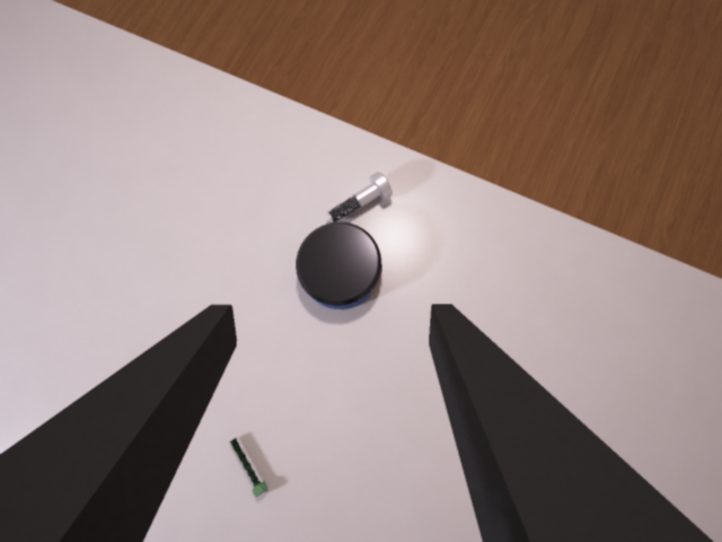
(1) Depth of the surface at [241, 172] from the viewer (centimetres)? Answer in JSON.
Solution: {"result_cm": 45.8}
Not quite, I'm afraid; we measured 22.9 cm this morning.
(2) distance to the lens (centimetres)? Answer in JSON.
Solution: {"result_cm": 22.9}
